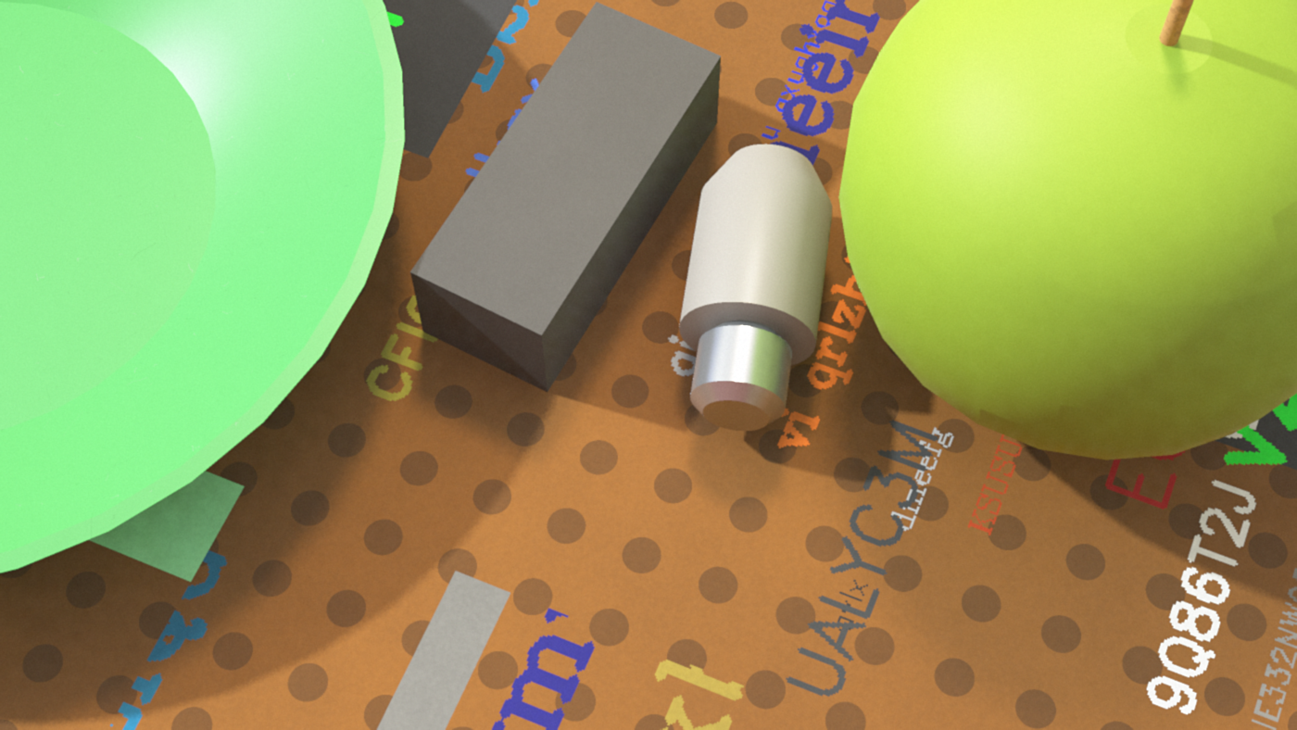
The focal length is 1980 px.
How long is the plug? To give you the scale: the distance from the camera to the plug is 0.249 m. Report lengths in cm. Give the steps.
Distance ≈ 24.9 cm (given)
Edges: (732, 429), (778, 145)
Apparent span = √((778 - 732)² + (429 - 145)²) = 288 px
Physical span = distance · apparent span / focal length = 24.9 · 288 / 1980 = 3.6 cm
